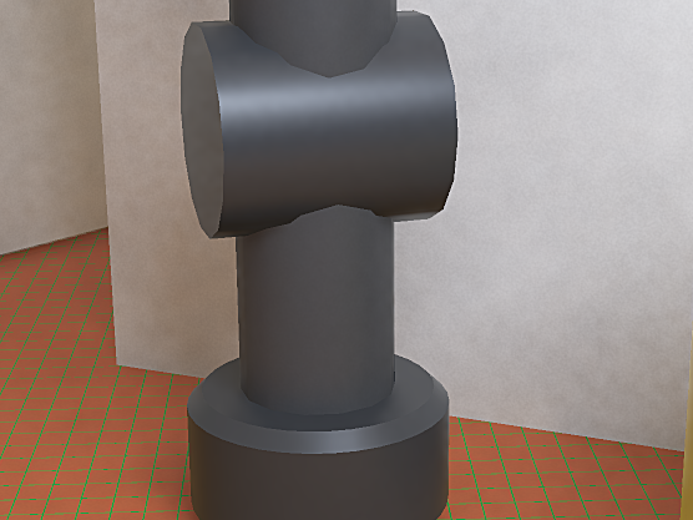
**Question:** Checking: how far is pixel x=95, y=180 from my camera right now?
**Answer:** 644 mm

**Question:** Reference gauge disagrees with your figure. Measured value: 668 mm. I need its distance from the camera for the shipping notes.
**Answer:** 668 mm

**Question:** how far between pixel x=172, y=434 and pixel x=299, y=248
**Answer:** 116 mm

